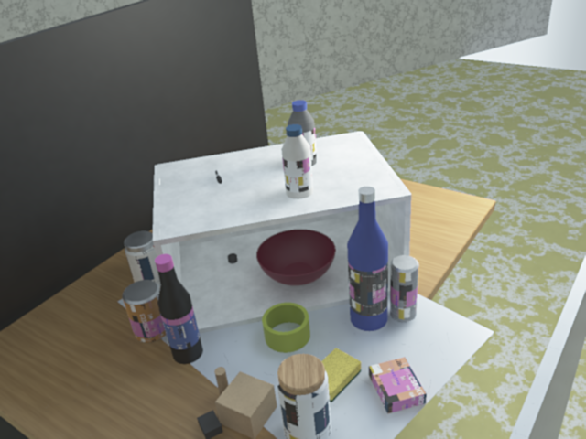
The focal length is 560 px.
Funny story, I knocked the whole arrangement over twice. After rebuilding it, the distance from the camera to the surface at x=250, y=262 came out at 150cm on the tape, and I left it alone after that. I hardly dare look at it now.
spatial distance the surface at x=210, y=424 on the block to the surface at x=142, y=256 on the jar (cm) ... 48
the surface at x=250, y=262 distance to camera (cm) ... 150
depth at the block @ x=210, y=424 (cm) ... 106
